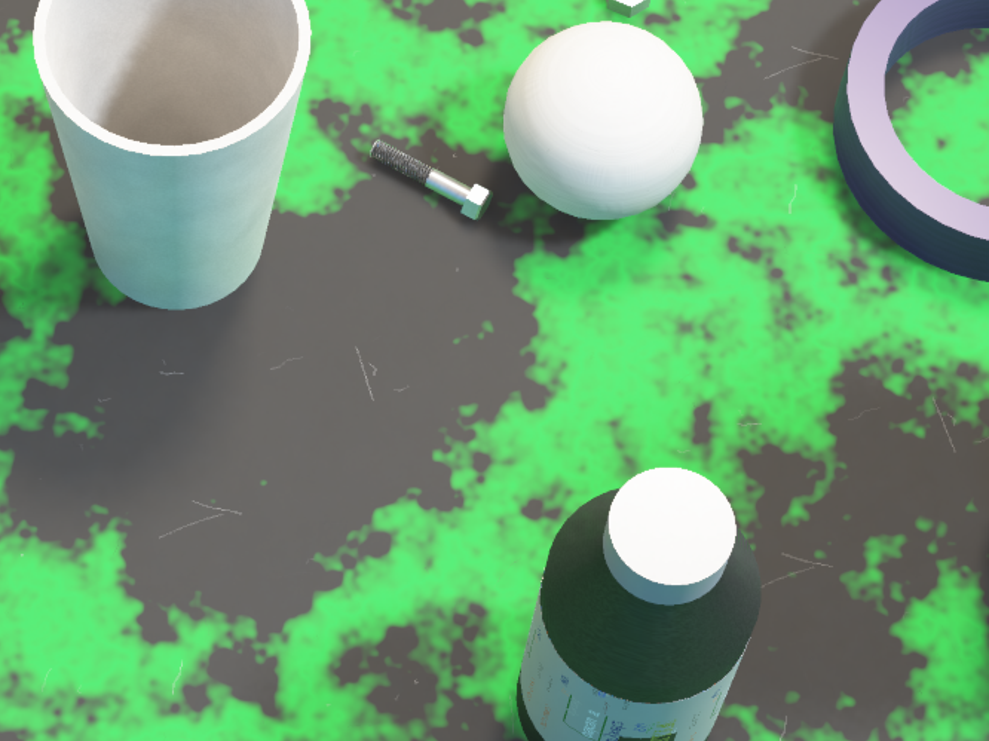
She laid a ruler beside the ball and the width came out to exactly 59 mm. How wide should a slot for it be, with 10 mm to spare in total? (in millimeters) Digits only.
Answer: 69
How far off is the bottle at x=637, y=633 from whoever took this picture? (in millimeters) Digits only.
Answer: 817
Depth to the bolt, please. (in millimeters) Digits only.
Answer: 988
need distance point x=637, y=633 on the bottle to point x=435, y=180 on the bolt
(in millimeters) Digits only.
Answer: 214
